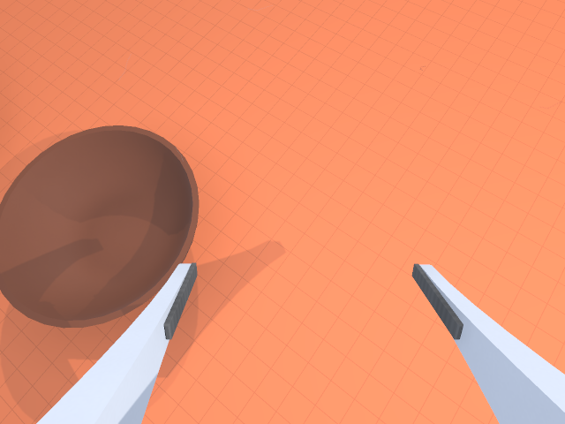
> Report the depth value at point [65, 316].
15 centimeters
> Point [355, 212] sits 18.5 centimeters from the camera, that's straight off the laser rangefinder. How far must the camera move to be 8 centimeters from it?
10.5 centimeters
